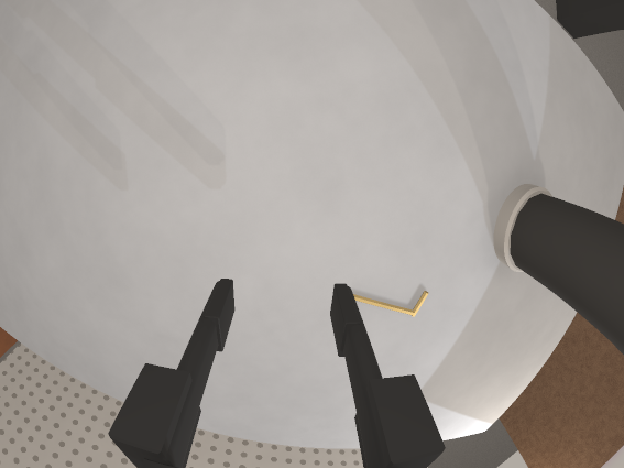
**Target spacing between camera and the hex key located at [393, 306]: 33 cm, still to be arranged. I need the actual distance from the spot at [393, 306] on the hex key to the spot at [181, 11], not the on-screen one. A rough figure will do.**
About 31 cm apart.

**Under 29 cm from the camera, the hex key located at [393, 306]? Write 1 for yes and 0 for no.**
1

